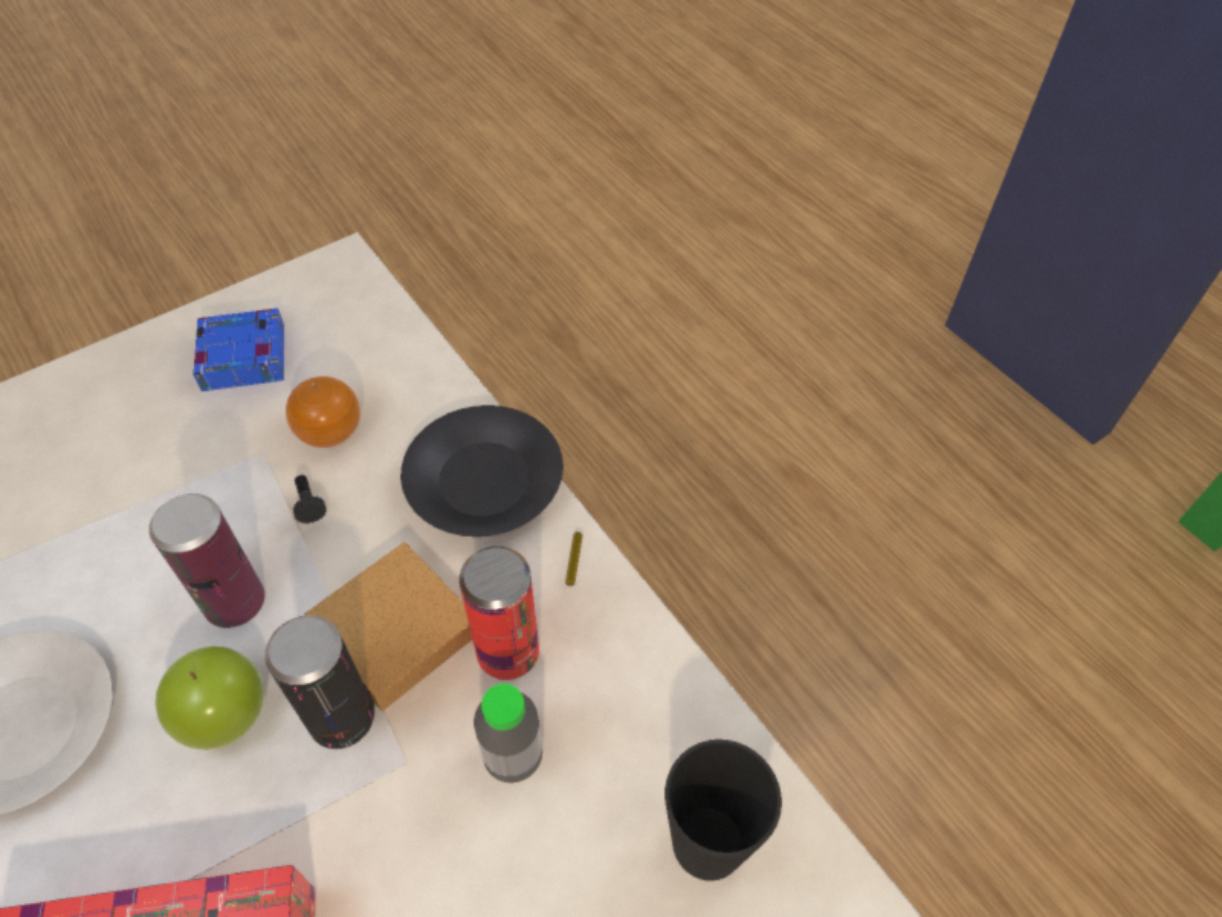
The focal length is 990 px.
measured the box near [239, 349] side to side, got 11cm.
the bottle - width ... 5.7cm
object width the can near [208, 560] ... 6.4cm
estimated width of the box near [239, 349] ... 11cm
